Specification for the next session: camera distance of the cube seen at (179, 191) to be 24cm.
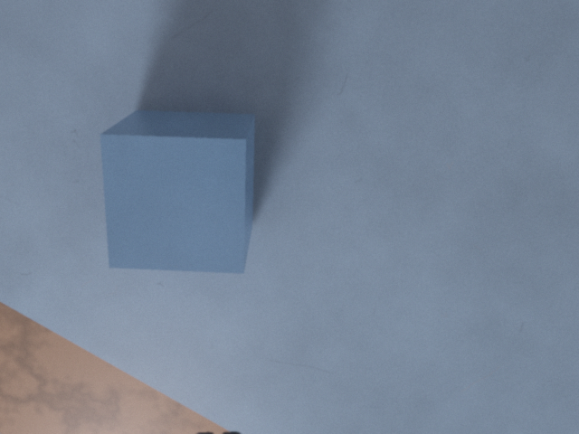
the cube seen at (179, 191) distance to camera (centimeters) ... 18.4
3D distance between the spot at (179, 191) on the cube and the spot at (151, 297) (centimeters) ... 7.8
